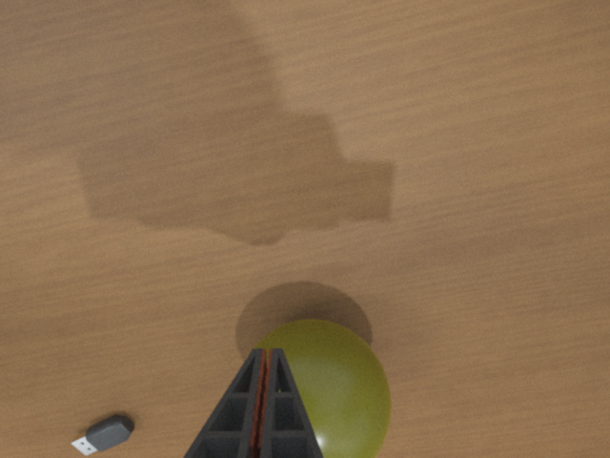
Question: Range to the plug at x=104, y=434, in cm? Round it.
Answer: About 22 cm from the camera.

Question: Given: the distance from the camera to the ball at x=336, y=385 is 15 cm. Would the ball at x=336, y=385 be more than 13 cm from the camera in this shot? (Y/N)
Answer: Y

